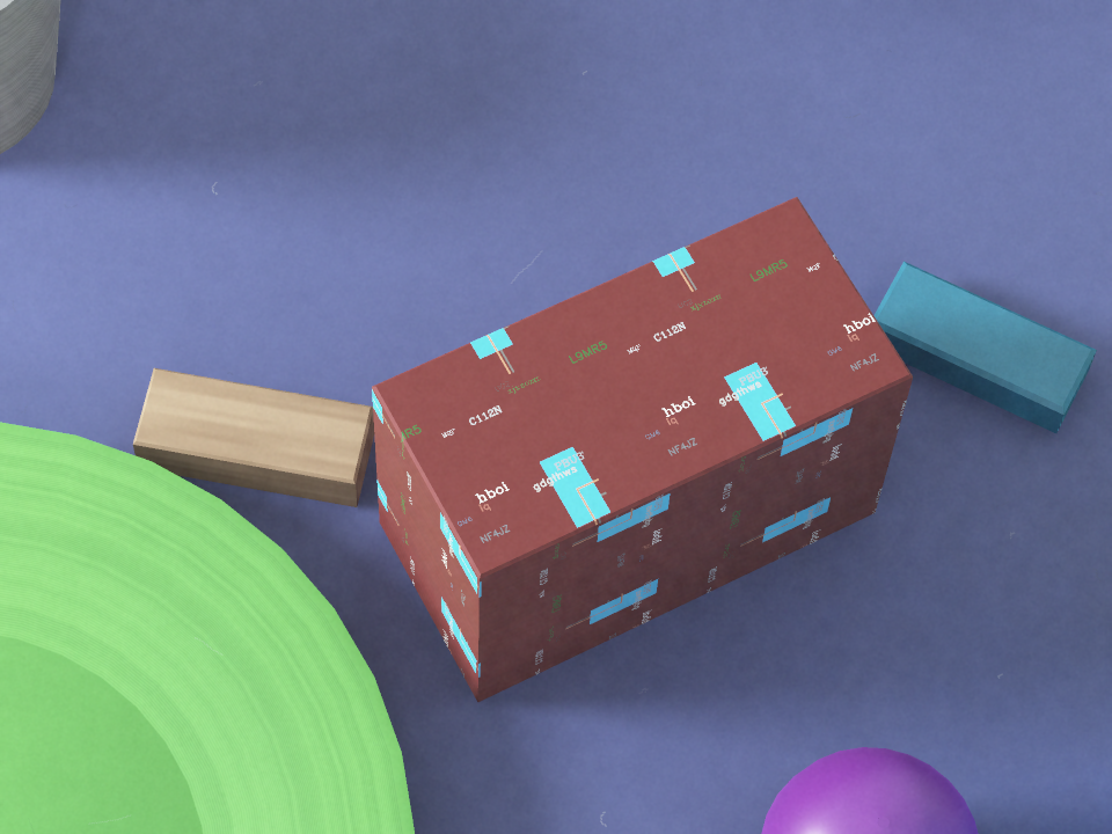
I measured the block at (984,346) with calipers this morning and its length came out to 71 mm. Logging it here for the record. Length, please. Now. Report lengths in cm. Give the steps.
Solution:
Physical size ≈ 7.1 cm (as stated)
No estimate is needed, so the answer is 7.1 cm.
